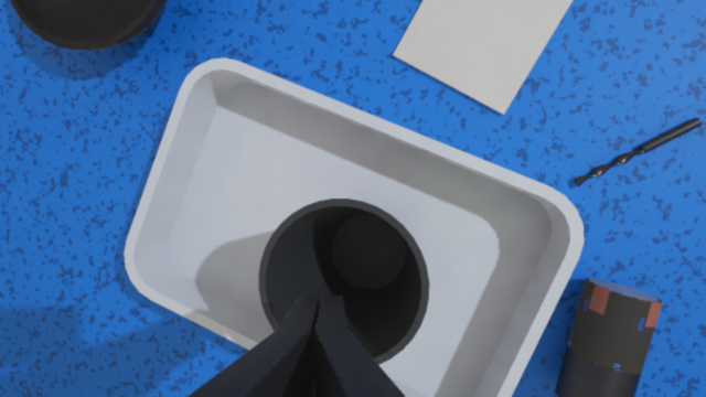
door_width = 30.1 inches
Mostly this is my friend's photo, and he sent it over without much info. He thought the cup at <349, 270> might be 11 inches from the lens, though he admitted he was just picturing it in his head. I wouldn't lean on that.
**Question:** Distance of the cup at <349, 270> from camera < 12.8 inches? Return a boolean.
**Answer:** true

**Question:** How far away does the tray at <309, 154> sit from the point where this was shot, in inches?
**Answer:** 9.9 inches

